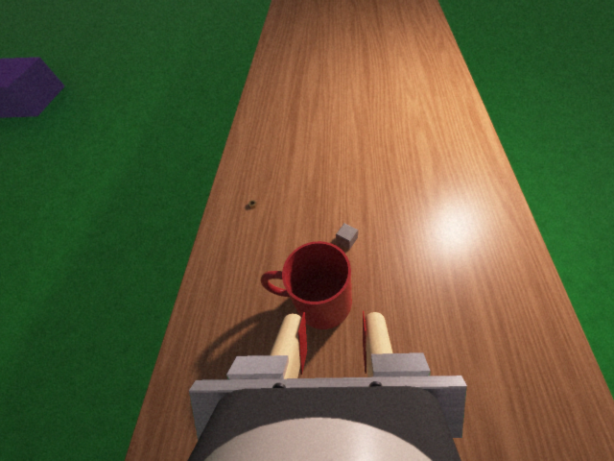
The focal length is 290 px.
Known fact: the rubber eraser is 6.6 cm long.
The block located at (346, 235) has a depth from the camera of 44.2 cm.
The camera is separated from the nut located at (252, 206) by 52.5 cm.
